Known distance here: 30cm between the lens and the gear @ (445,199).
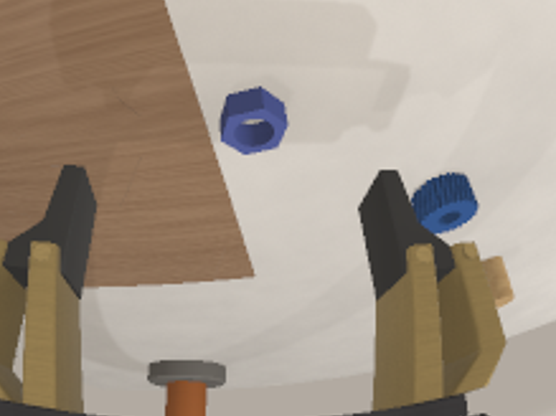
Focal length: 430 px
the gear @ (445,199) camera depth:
30cm
